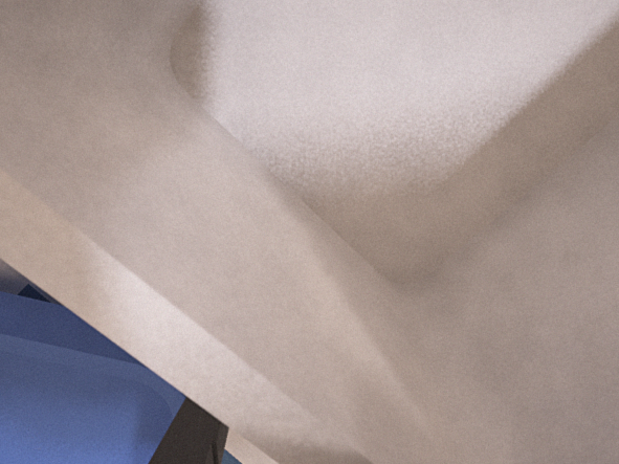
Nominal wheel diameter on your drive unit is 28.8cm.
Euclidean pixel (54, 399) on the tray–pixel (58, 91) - 13.3cm
